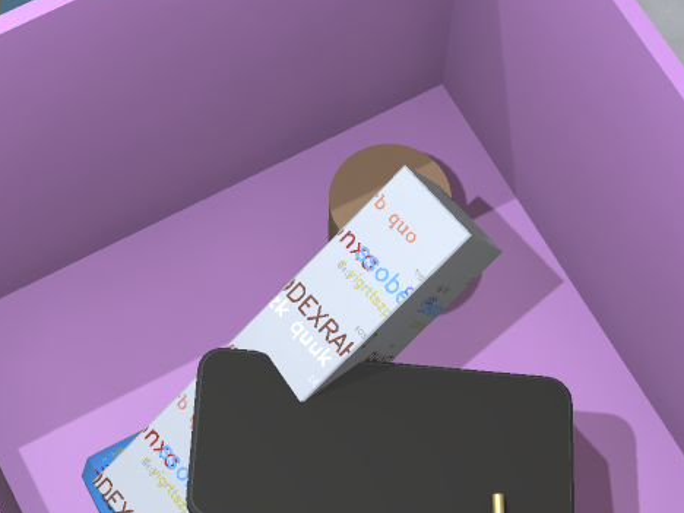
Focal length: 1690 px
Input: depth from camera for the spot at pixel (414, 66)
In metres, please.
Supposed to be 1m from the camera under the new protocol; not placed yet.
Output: 0.839
